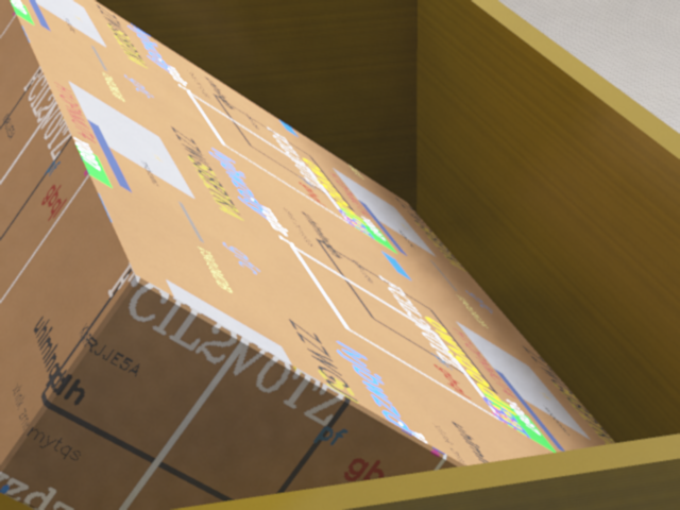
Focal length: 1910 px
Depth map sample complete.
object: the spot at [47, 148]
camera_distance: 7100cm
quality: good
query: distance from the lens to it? That 7100cm doesn't fit this picture. I'd estimate 44.1cm.
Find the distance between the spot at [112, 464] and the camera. 37cm.
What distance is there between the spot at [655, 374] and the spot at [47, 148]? 20.6cm.
